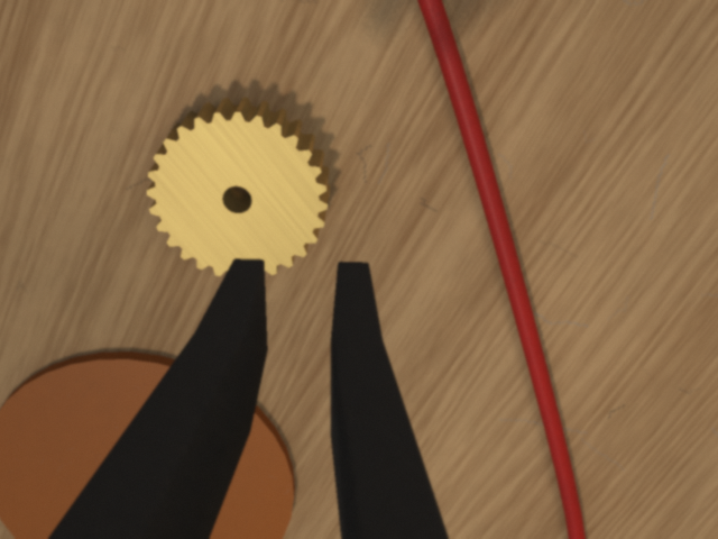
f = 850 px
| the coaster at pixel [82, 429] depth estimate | 248 mm |
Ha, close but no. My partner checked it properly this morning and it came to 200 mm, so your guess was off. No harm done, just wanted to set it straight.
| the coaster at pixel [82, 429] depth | 200 mm |
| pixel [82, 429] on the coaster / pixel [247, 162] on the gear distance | 83 mm |
